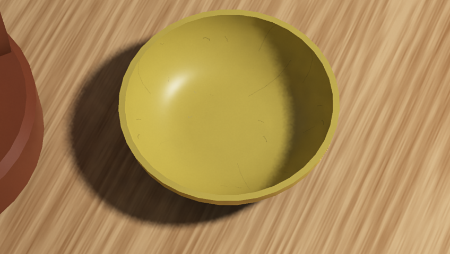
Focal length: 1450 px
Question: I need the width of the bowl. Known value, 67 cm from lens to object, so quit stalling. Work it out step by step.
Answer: Distance ~ 67.0 cm (as stated)
Edge pixels: (119, 107), (339, 107)
Span in the image = 339 - 119 = 220 px
Actual span = distance * span in the image / focal length = 67.0 * 220 / 1450 = 10.2 cm
